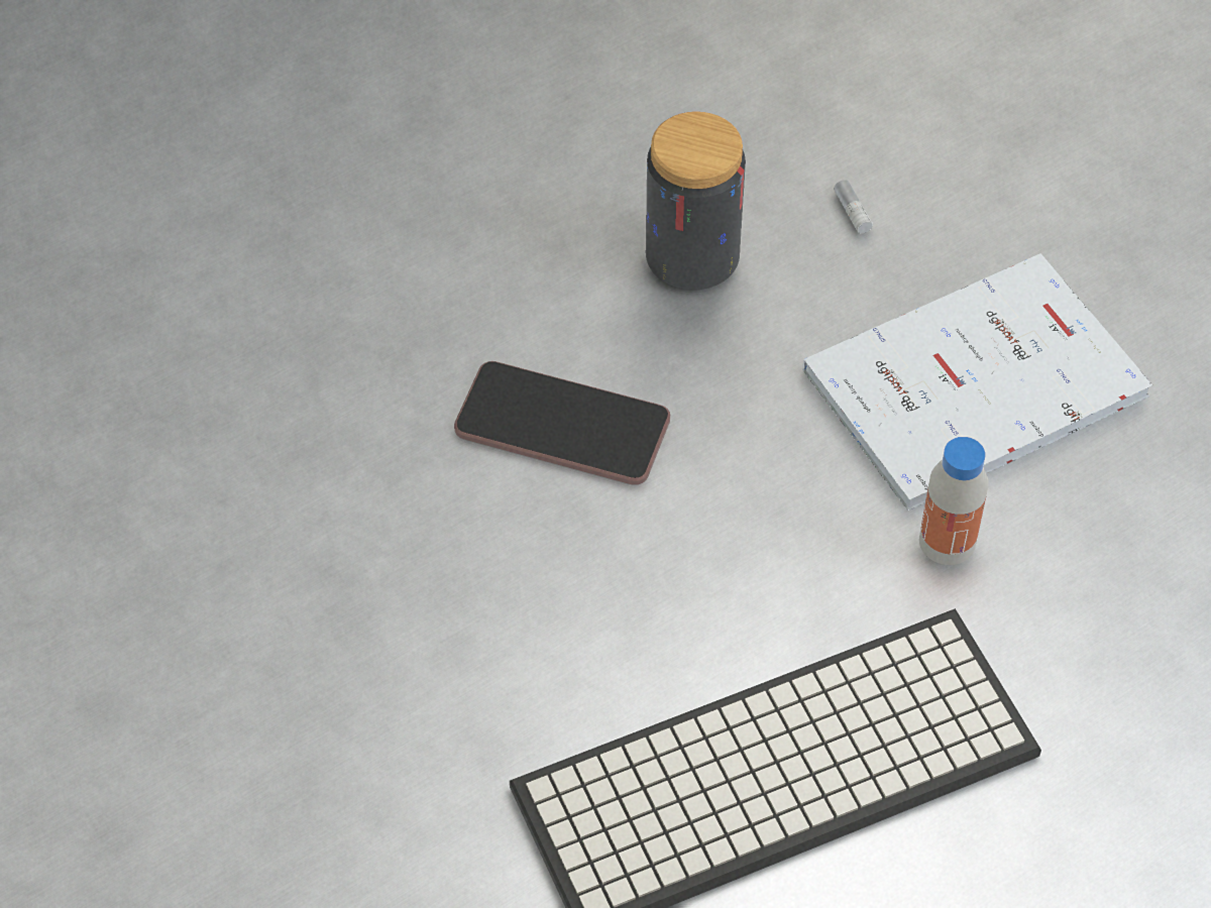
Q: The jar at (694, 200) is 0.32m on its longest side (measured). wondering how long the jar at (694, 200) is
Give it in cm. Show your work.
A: Actual size ≈ 32.0 cm (from the question)
So the length is 32.0 cm.
